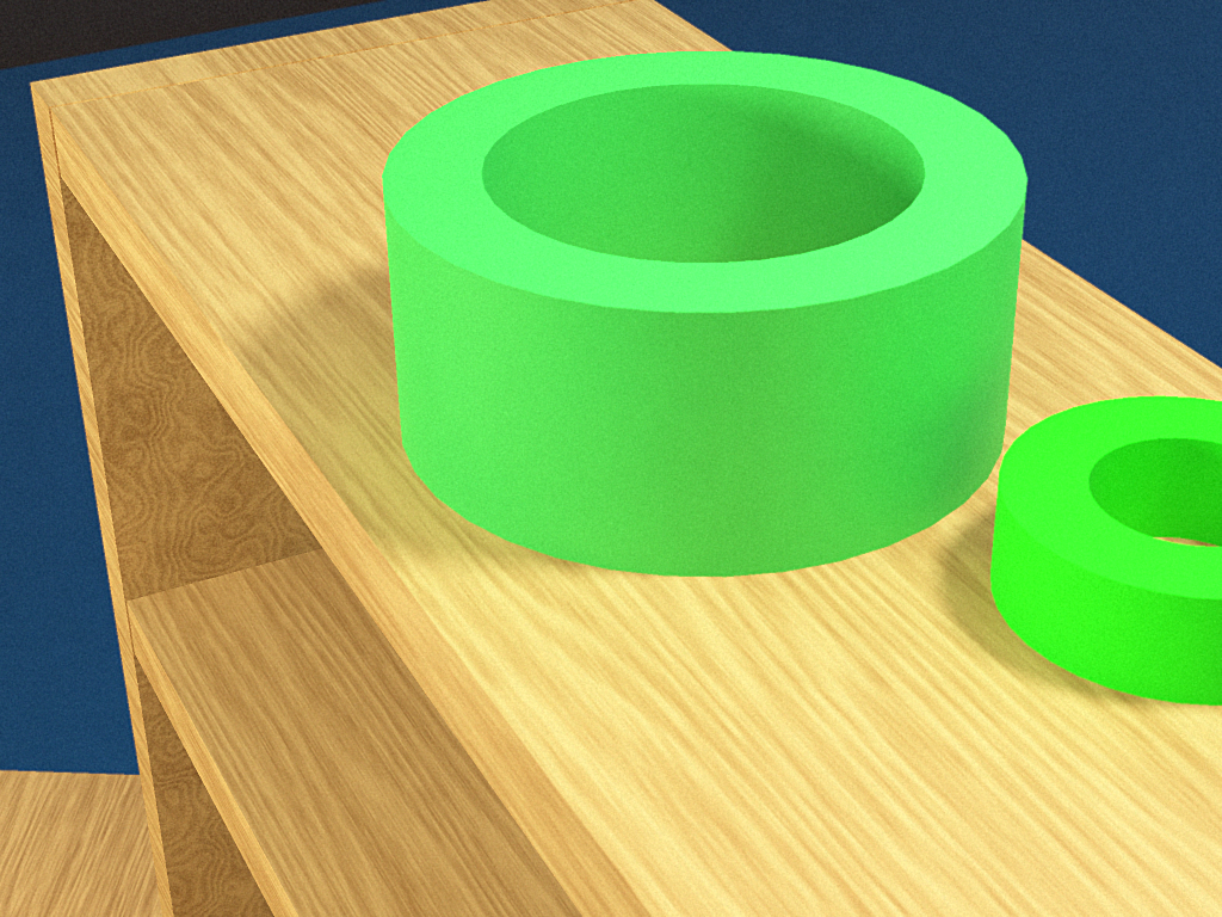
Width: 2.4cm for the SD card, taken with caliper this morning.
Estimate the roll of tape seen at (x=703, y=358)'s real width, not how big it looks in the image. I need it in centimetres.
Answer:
10.5cm
